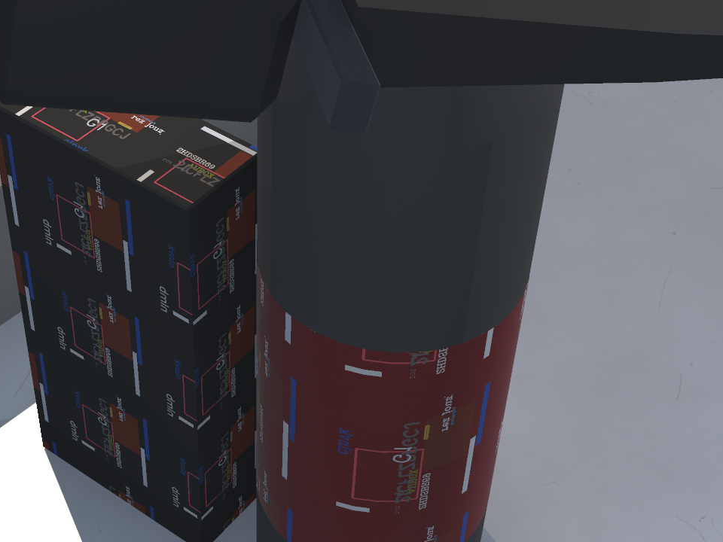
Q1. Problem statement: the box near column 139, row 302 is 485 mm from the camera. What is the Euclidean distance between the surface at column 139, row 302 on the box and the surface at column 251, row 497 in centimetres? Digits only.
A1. 12.6

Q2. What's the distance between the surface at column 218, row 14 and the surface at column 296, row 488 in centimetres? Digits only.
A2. 29.9

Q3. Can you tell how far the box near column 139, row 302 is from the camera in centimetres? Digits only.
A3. 48.5

